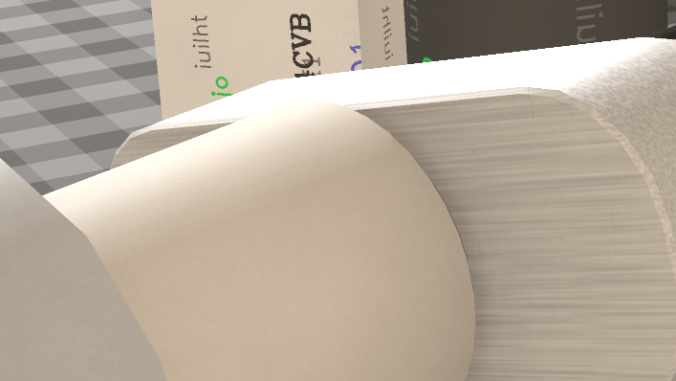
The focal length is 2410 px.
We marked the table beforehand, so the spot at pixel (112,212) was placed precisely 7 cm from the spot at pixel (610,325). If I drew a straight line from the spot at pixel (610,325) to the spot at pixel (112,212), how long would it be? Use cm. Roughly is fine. No need to estimate: it's 7 cm.
